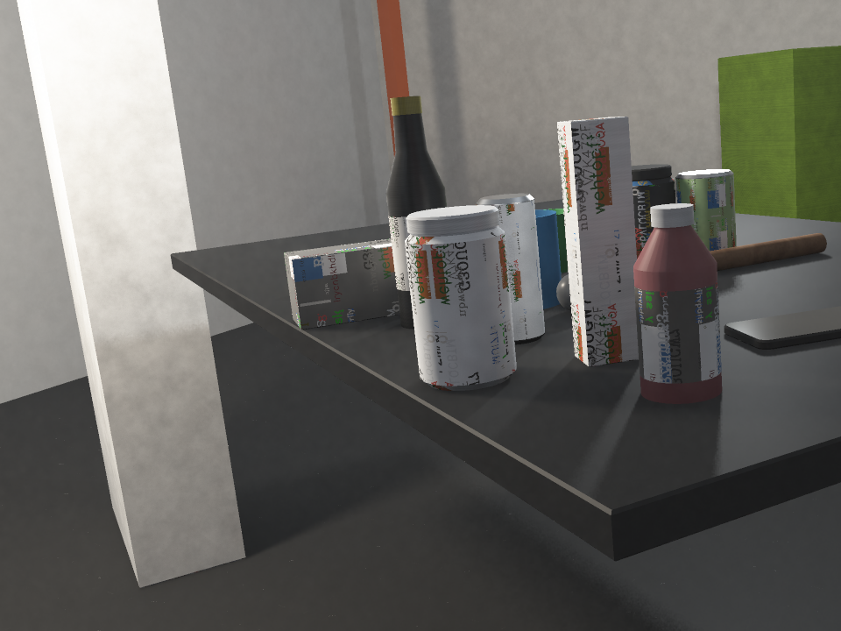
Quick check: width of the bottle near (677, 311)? It's about 5.7 centimetres across.
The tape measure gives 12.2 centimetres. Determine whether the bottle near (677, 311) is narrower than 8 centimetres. no
